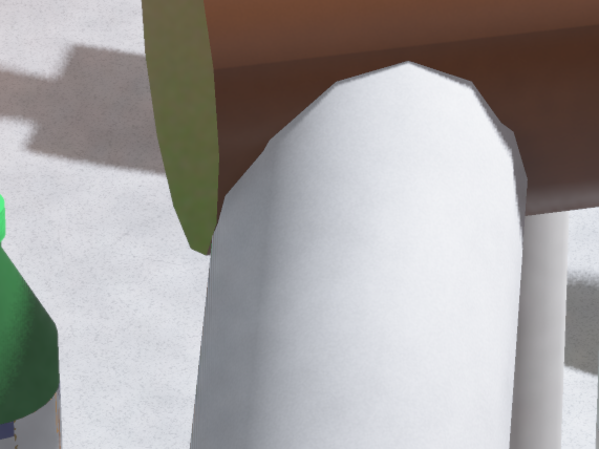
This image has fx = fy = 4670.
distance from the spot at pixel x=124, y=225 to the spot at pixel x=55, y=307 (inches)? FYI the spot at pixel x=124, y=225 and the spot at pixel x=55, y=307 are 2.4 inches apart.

2.4 inches

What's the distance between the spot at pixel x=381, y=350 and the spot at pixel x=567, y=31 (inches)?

3.3 inches

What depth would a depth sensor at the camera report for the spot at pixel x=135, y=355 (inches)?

64.1 inches

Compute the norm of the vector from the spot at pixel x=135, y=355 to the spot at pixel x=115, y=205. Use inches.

4 inches

